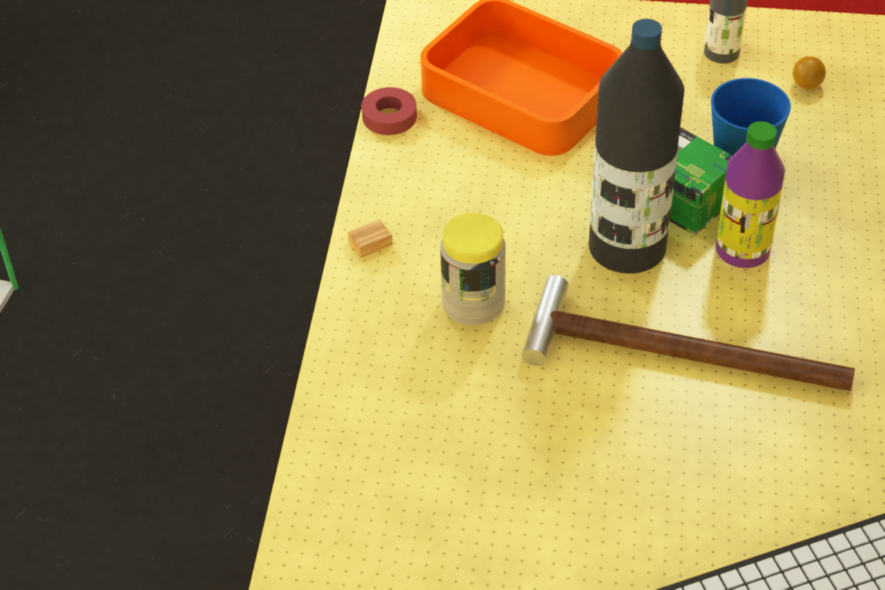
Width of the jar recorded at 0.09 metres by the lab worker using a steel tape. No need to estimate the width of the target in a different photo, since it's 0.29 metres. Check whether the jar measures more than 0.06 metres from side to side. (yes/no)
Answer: yes
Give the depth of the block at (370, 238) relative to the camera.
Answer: It's 2.51 metres away.
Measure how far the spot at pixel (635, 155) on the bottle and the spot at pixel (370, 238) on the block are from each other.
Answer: Straight line: 0.44 metres.
